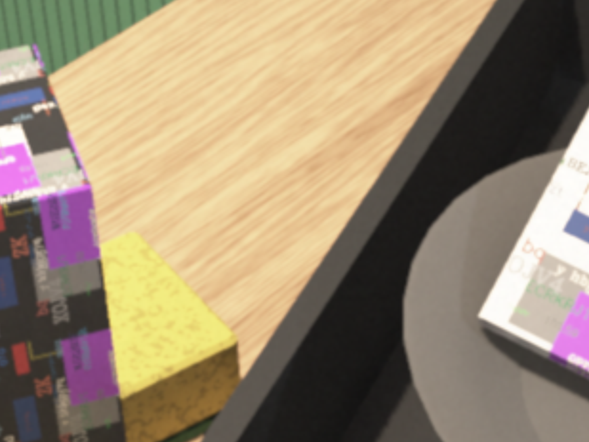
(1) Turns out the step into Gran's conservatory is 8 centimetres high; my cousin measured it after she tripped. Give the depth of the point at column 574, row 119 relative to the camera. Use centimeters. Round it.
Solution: 90 centimetres from the camera.
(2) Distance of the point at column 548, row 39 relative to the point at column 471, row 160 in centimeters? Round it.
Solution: Looks like 9 centimetres.
